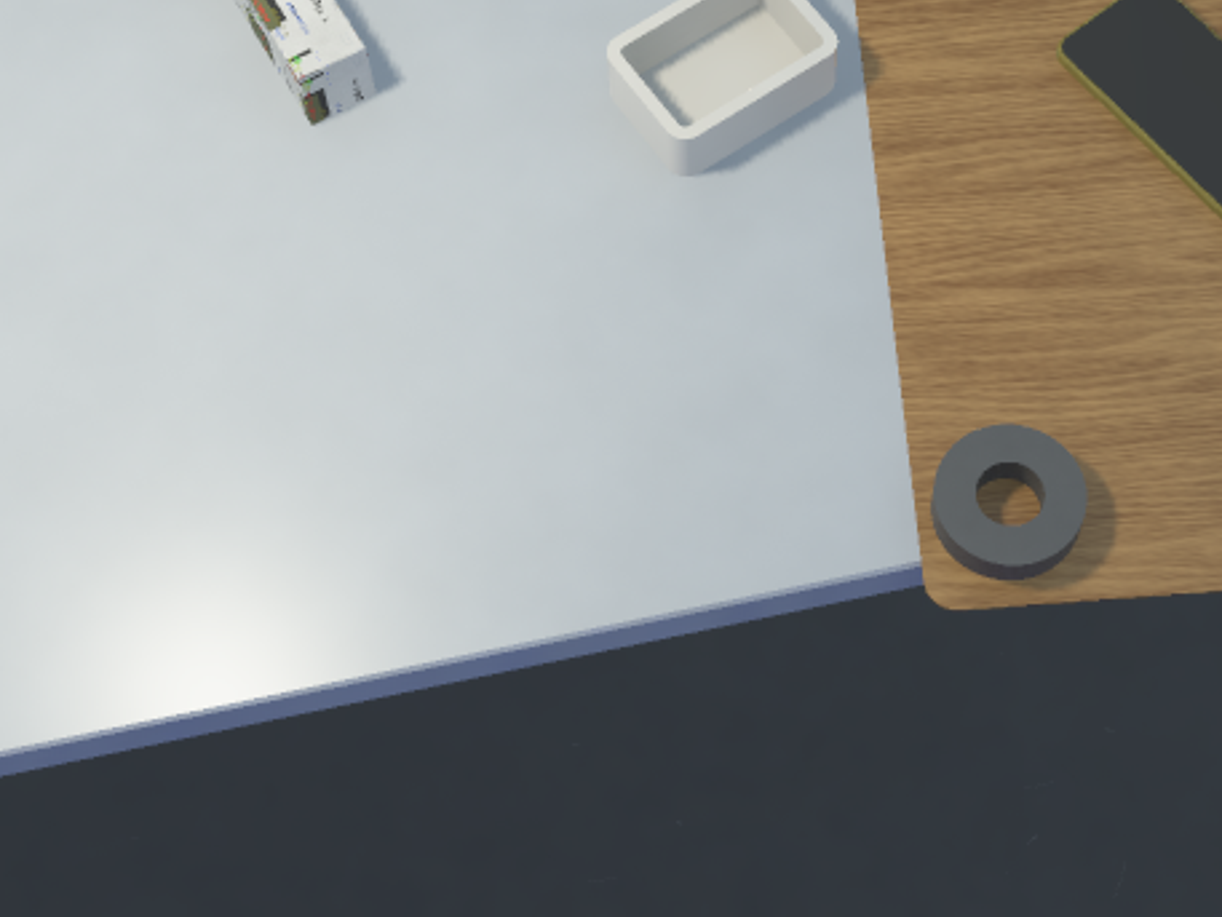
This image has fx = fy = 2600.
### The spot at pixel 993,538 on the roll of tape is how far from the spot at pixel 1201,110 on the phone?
10.3 inches

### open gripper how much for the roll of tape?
2.8 inches

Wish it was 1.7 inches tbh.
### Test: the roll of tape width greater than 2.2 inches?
yes

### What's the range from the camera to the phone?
51.4 inches

